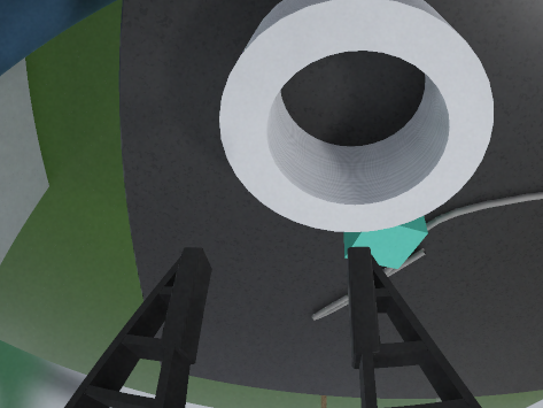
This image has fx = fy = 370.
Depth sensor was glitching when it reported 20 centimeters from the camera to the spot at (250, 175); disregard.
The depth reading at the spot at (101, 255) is 189 centimeters.
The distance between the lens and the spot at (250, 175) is 16.5 centimeters.
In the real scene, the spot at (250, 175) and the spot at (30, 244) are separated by 234.9 centimeters, point to point.
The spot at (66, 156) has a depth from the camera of 141.6 centimeters.
